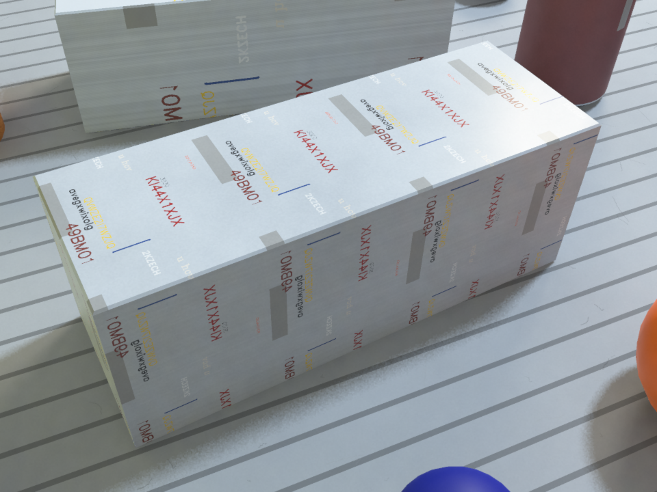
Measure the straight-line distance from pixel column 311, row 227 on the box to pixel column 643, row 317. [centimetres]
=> Approximately 16 cm
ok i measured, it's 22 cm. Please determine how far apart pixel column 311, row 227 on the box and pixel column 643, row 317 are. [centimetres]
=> 22 cm
